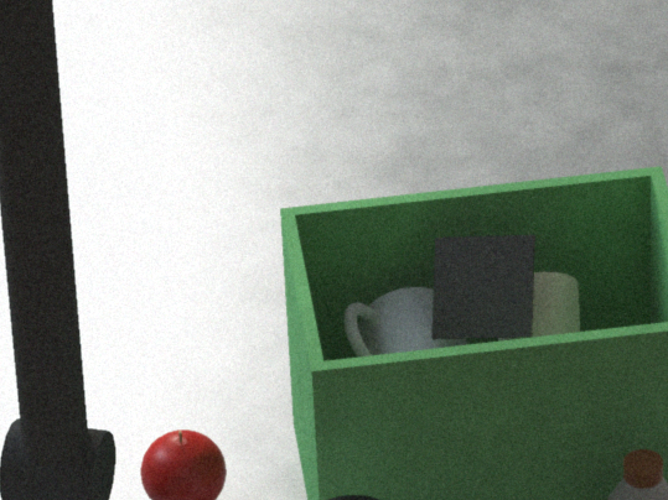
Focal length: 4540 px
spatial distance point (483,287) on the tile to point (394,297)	8 centimetres
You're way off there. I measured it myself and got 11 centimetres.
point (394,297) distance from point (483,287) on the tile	11 centimetres
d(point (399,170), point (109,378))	48 centimetres
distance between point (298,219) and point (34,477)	39 centimetres
